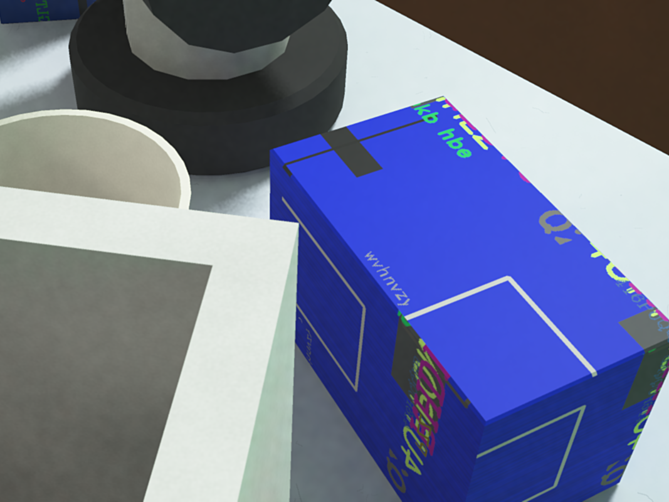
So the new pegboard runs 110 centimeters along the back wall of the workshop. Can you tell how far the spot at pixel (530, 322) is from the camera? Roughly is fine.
30 centimeters
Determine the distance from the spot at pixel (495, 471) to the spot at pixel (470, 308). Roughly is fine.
5 centimeters
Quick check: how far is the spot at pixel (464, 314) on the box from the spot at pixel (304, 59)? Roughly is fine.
20 centimeters
